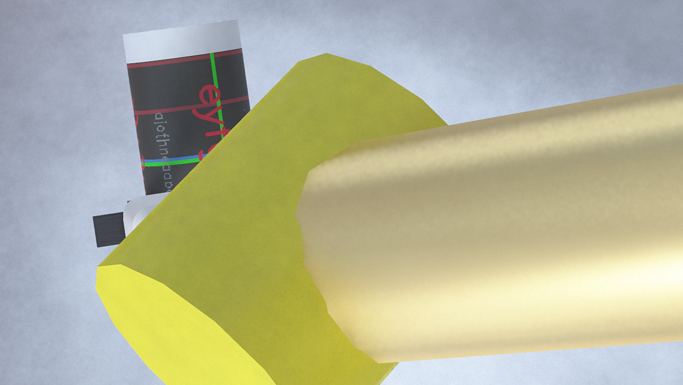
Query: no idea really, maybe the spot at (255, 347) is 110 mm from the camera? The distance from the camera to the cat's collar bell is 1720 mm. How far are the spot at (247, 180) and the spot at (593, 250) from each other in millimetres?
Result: The distance is about 143 mm.
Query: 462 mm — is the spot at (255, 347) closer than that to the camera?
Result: no
